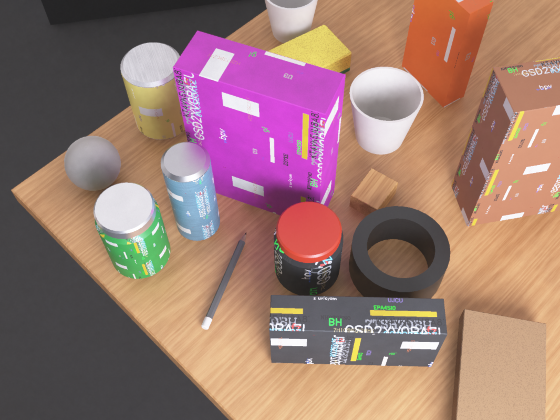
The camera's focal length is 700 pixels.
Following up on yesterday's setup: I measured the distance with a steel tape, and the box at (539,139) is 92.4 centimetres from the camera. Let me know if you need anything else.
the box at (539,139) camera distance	92.4 centimetres.
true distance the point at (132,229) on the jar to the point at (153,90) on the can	25.4 centimetres.
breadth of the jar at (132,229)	8.6 centimetres.
